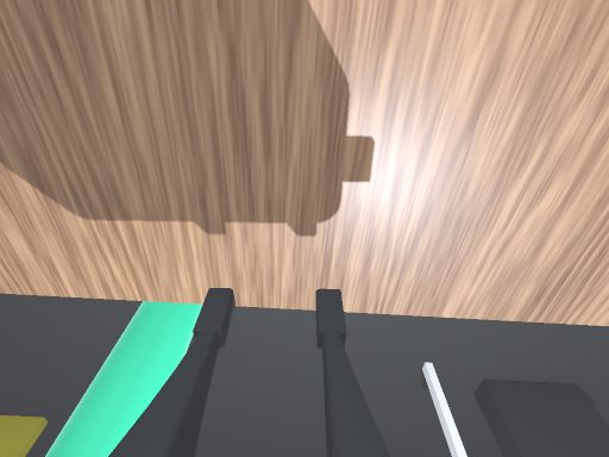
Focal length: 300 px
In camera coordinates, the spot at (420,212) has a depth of 116 mm.
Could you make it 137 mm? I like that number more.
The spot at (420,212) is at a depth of 116 mm.
